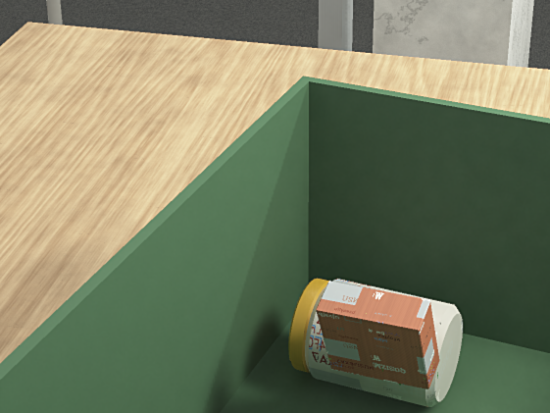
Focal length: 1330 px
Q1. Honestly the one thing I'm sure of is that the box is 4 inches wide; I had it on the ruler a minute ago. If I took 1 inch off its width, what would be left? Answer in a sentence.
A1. Going by the figure you gave, it's 3 inches.

